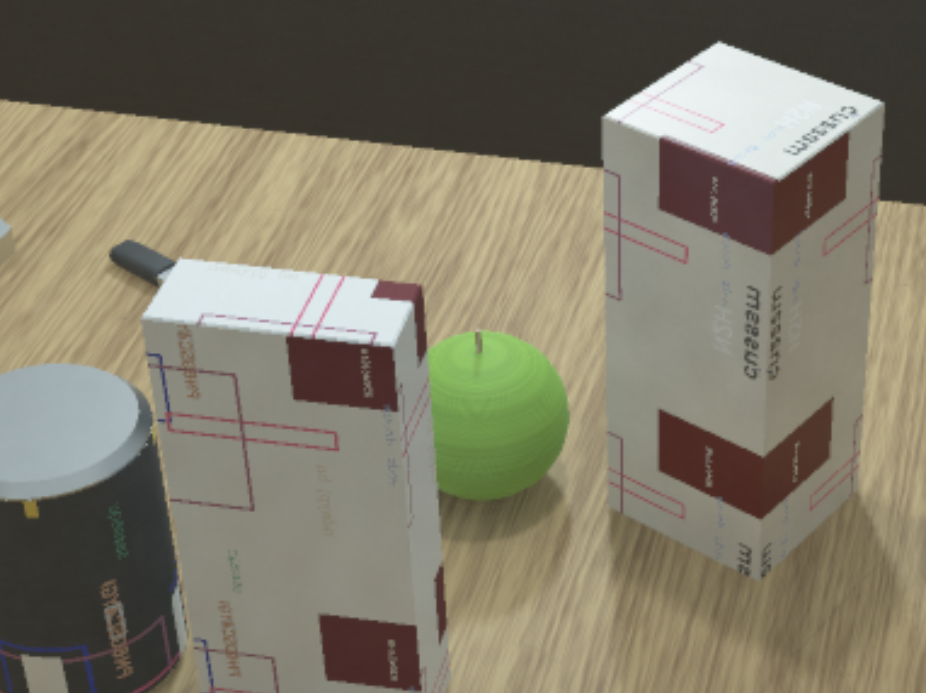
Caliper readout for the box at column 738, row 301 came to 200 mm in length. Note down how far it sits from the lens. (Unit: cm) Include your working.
True size = 20.0 cm (given)
Edges: (712, 555), (747, 54)
Apparent size = sqrt((747 - 712)^2 + (555 - 54)^2) = 502 px
Focal length: about 2260 px
Depth = focal length * true size / apparent size = 2260 * 20.0 / 502 = 90.0 cm
